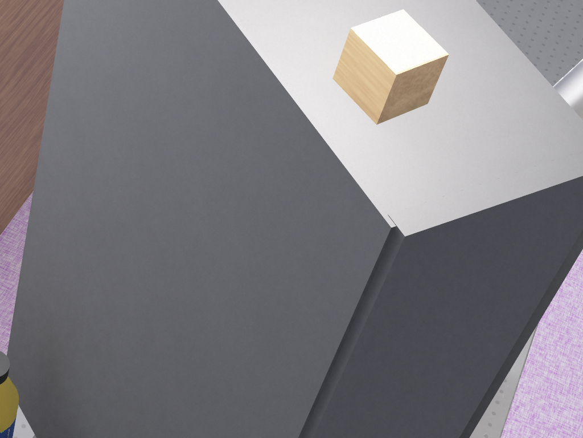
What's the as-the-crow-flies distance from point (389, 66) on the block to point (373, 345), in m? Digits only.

0.177

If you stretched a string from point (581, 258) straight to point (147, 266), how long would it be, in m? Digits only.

1.849

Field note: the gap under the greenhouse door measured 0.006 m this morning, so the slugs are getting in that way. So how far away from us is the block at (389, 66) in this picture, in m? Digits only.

0.835

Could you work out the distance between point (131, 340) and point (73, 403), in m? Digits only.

0.178

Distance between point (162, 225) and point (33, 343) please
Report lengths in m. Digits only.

0.35

